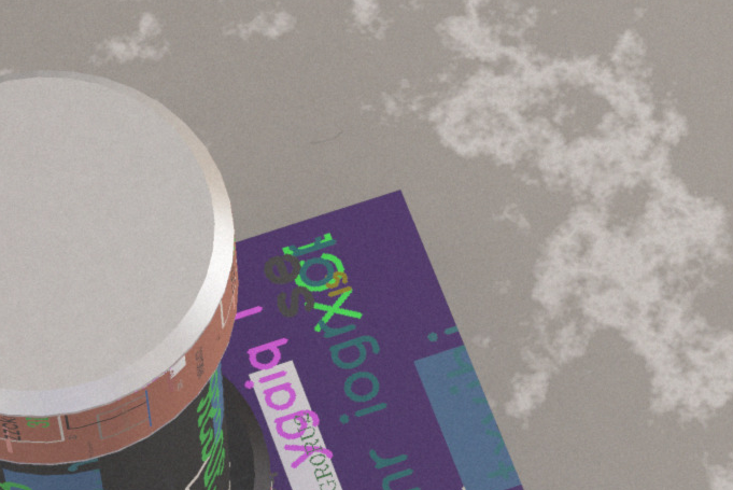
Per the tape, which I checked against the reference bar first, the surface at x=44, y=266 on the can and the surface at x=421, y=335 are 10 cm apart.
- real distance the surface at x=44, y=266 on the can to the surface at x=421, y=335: 10 cm
